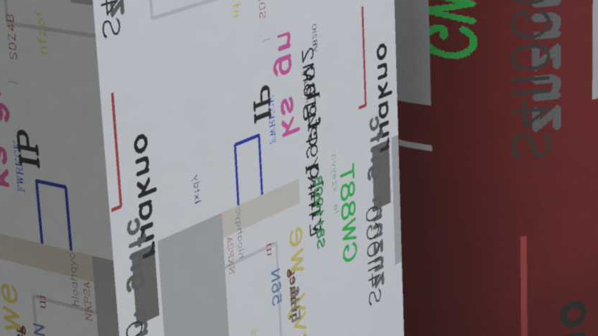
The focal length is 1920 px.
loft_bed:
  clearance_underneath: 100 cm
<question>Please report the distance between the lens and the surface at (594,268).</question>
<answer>It's about 42.7 cm away.</answer>
